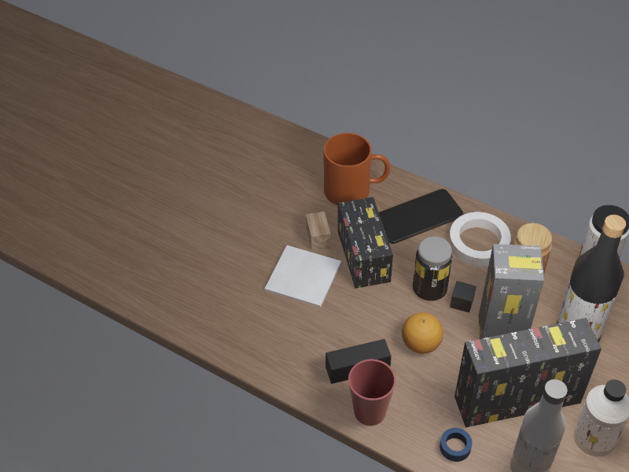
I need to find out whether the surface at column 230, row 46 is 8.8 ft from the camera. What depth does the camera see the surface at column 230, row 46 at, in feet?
10.7 ft
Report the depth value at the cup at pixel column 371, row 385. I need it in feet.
5.3 ft
